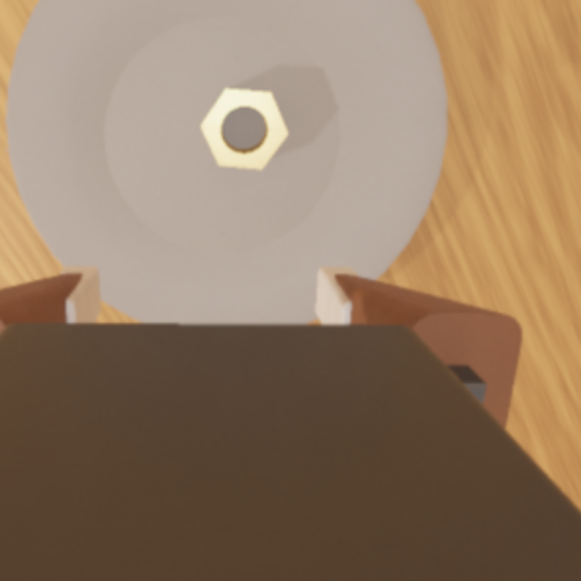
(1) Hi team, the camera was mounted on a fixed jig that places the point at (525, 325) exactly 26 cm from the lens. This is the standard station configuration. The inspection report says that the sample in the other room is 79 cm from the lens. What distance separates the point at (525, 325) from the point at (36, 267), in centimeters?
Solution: 27
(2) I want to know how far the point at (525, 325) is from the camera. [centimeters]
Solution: 26
